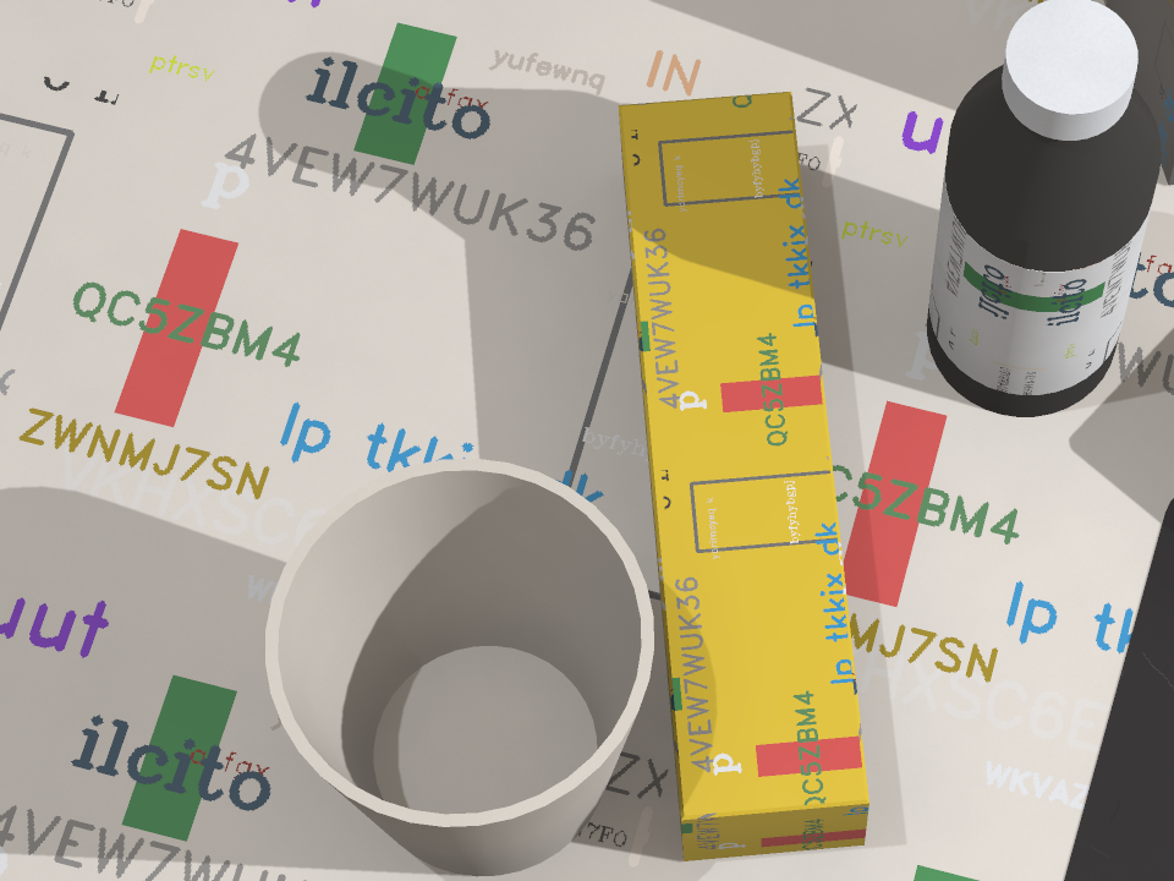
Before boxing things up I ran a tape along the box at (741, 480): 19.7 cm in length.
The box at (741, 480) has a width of 4.5 cm.
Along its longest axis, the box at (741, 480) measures 19.7 cm.
